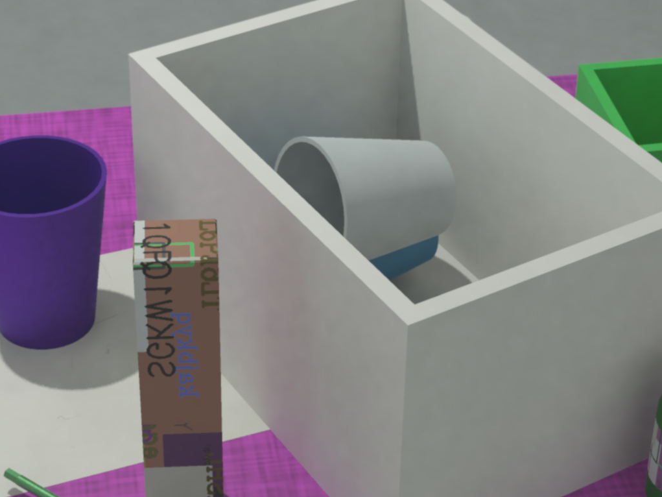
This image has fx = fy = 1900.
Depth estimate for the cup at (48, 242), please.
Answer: 111.3 cm
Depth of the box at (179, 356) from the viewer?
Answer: 96.6 cm
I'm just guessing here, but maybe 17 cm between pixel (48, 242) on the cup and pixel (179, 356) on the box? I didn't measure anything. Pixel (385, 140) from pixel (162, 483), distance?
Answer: 24.7 cm
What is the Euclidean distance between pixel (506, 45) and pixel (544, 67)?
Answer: 8.7 cm
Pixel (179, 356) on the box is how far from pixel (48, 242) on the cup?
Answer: 18.1 cm
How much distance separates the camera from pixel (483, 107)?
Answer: 116.4 cm
